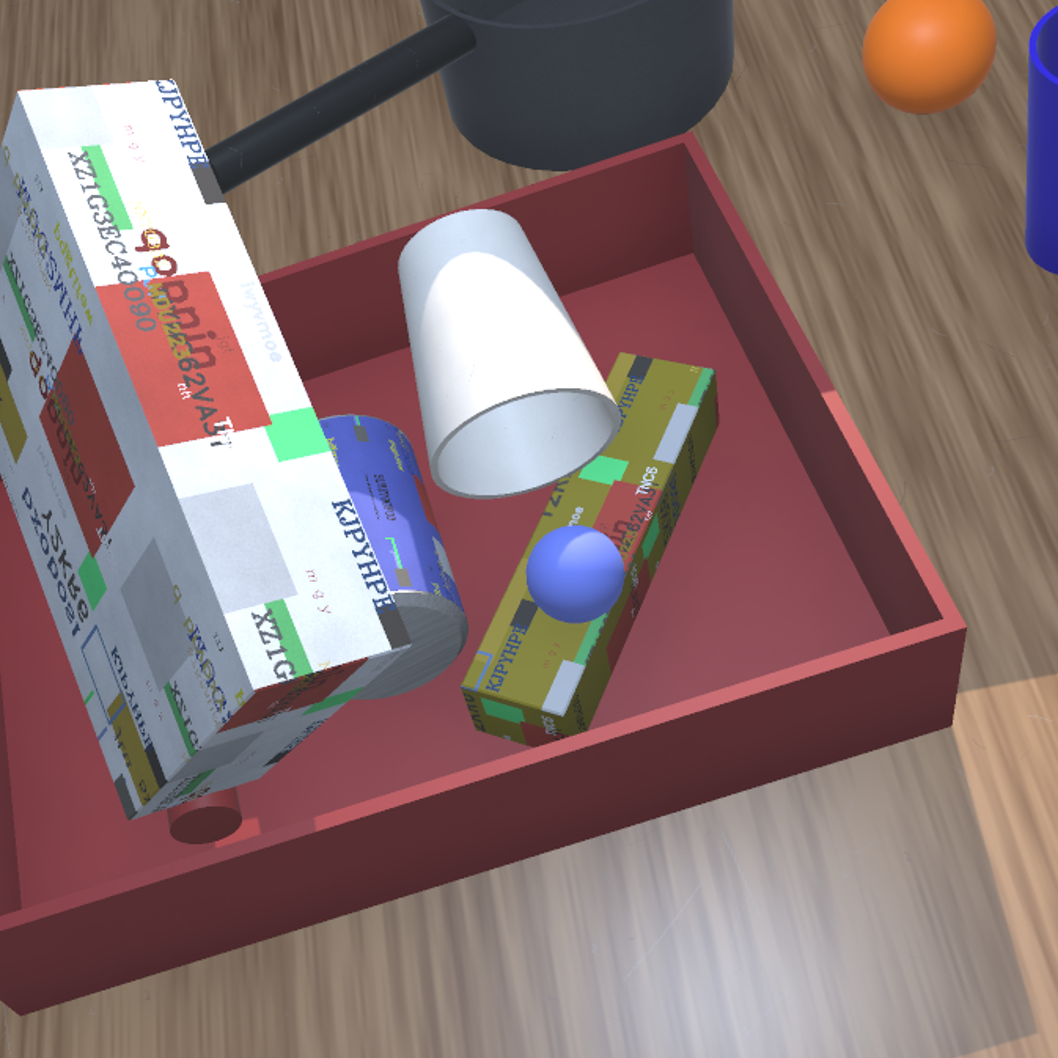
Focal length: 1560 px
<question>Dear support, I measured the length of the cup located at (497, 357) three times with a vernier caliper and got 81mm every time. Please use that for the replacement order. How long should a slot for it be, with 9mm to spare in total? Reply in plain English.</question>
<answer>Going by the figure you gave, it's 90mm.</answer>
